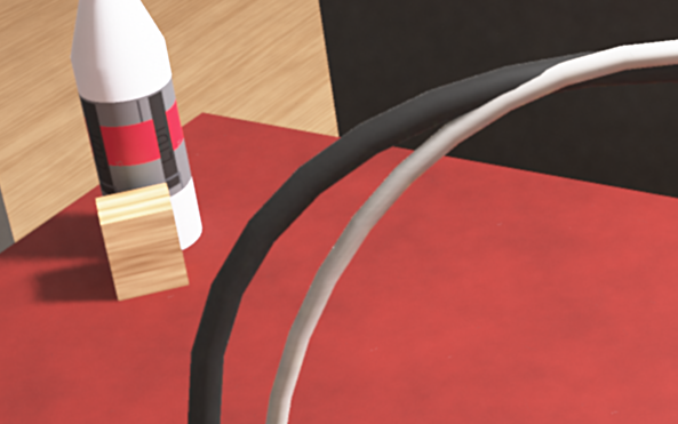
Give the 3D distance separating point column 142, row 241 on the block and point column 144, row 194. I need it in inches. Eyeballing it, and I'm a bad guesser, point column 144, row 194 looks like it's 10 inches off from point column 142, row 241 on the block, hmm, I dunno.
1.3 inches
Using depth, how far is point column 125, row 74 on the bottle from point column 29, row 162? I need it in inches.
78.8 inches
